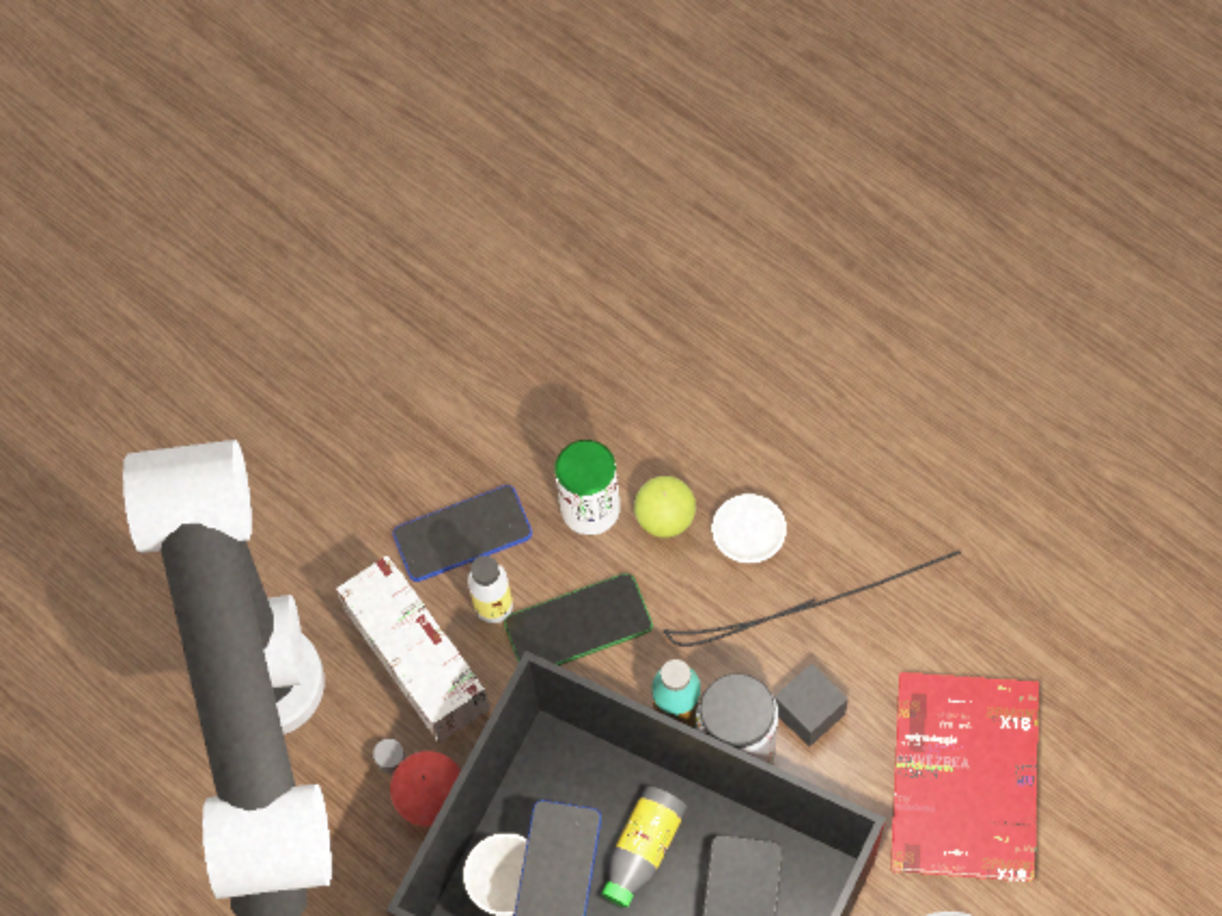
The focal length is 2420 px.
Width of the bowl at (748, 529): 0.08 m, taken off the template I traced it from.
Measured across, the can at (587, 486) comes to 0.06 m.
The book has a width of 0.15 m.
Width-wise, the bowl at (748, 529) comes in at 0.08 m.
